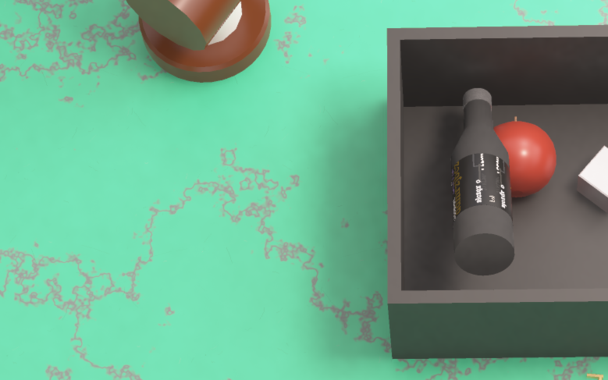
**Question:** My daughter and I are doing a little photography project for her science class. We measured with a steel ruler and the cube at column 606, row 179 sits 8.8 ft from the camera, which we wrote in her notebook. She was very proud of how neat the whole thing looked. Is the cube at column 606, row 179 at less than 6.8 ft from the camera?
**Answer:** No.

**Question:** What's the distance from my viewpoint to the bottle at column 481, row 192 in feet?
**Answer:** 8.4

